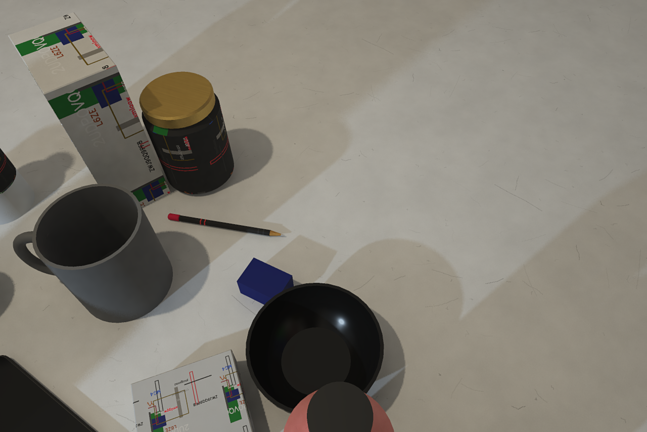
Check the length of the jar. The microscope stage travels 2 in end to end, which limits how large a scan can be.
5.1 in.

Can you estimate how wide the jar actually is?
3 in.

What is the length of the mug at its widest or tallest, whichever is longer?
5.1 in.

